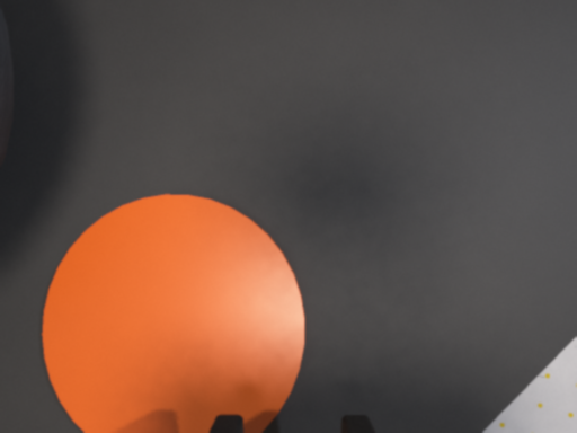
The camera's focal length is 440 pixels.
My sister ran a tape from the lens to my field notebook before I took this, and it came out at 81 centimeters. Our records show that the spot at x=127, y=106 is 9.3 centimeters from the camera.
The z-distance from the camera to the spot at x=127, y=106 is 9.3 centimeters.
